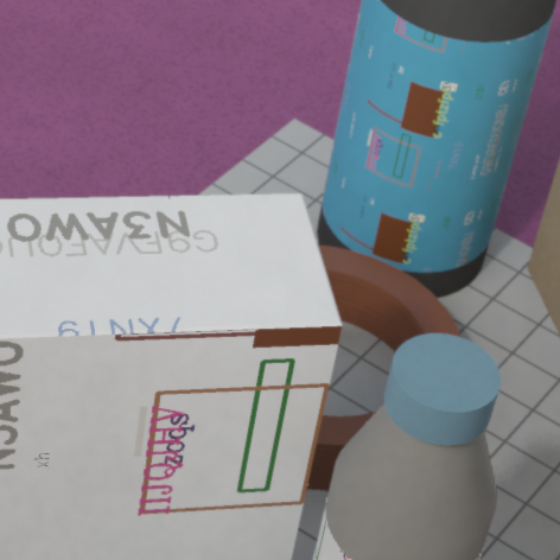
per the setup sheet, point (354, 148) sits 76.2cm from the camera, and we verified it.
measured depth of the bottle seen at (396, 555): 56.3cm
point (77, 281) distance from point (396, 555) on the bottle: 11.7cm
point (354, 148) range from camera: 76.2cm
